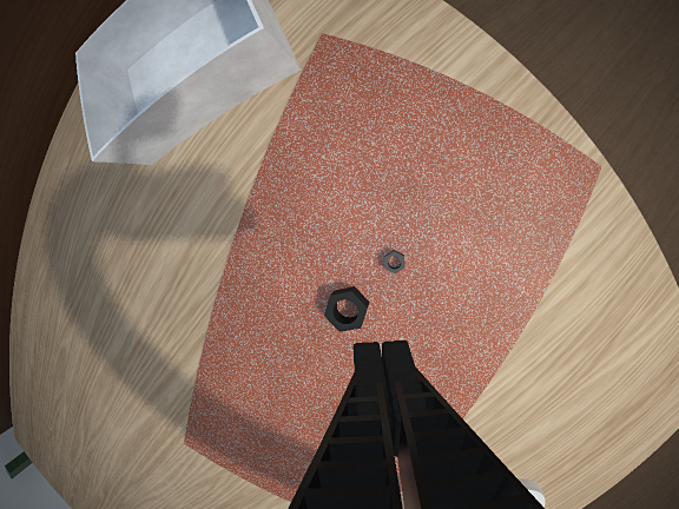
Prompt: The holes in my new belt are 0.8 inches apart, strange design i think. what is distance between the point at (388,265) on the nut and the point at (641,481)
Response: Around 86.8 inches.

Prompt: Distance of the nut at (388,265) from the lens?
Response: Around 10.2 inches.

